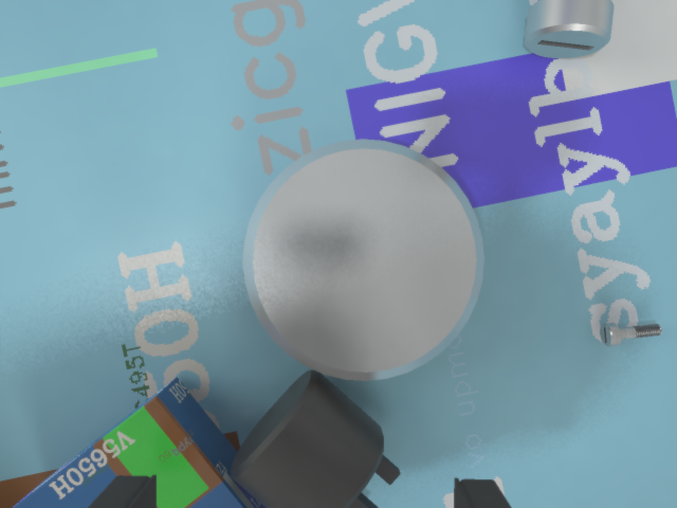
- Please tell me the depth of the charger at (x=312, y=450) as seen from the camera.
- 172 mm.
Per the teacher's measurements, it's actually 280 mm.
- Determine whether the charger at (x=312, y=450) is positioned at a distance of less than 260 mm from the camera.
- No.
